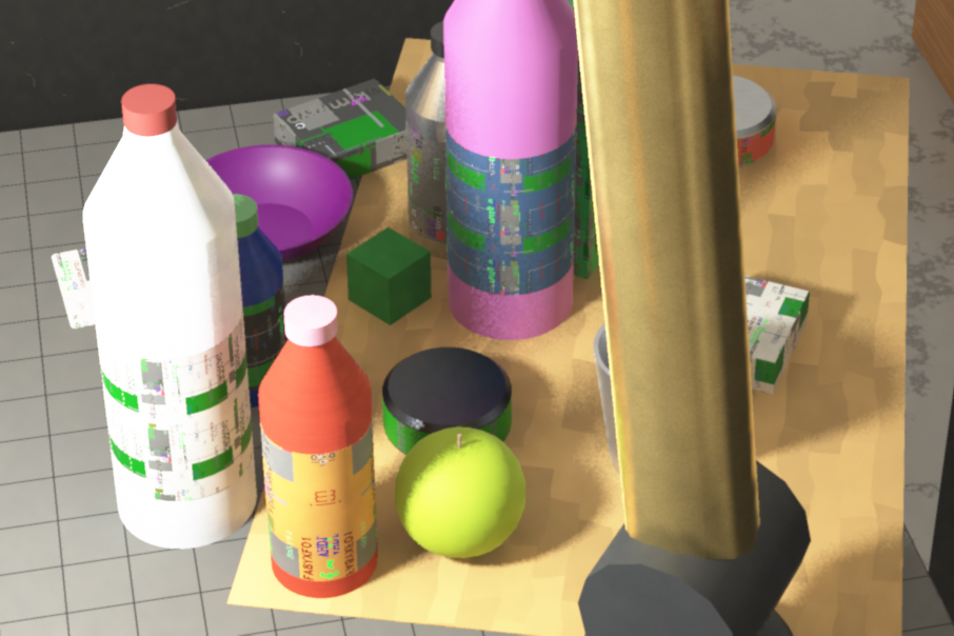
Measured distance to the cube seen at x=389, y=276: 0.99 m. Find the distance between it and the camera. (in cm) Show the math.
Depth = 99.0 cm (from the question)
Answer: 99.0 cm
